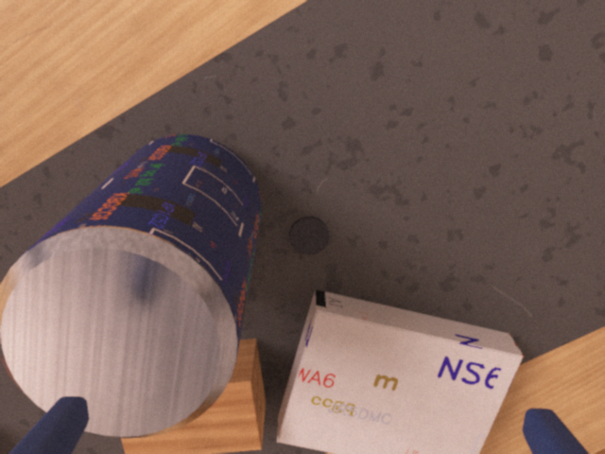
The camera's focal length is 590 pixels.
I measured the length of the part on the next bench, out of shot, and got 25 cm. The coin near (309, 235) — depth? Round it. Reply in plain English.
Relative to the camera, the coin near (309, 235) sits at a depth of 27 cm.
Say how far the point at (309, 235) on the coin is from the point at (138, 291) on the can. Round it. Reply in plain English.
The vector from the point at (309, 235) on the coin to the point at (138, 291) on the can has a length of 13 cm.
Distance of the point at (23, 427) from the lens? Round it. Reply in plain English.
The point at (23, 427) has a depth from the camera of 31 cm.
